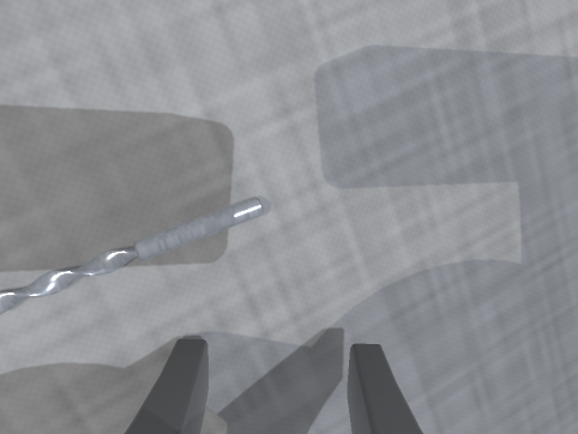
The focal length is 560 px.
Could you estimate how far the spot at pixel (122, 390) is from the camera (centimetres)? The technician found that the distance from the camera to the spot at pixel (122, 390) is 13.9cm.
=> 13.9cm
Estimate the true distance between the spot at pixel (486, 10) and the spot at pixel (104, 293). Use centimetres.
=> 12.3cm
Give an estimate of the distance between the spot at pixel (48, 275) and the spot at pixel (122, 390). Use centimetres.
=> 3.6cm
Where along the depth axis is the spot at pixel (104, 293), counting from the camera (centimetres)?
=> 13.2cm
